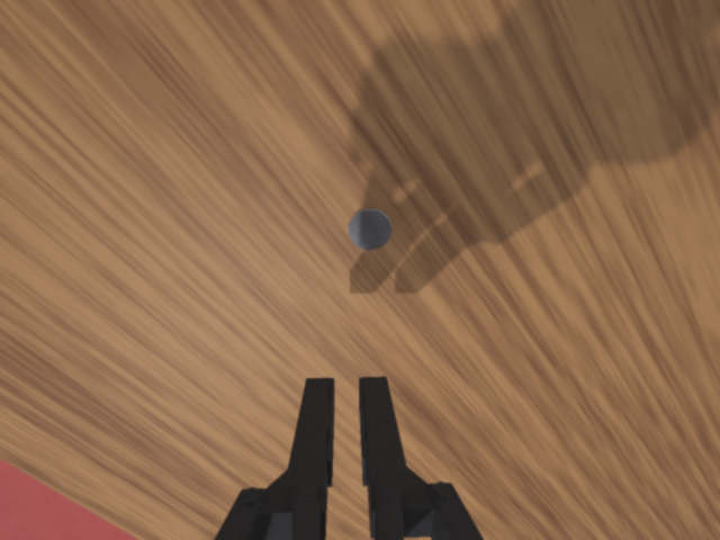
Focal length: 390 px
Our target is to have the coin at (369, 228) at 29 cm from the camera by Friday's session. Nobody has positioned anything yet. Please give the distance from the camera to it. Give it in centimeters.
~17.9 cm

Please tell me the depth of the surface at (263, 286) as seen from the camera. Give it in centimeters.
~19.2 cm

